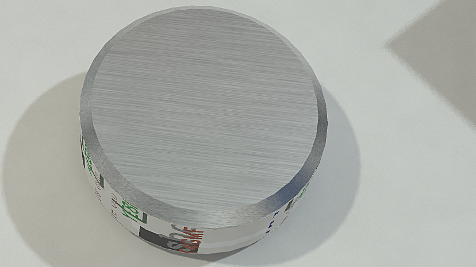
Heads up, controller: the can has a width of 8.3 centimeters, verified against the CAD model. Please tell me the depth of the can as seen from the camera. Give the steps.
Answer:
Actual size ≈ 8.3 cm (as stated)
Edges: (80, 130), (326, 130)
Apparent size = 326 - 80 = 246 px
Focal length ≈ 900 px
Distance = focal length * actual size / apparent size = 900 * 8.3 / 246 = 30.4 cm
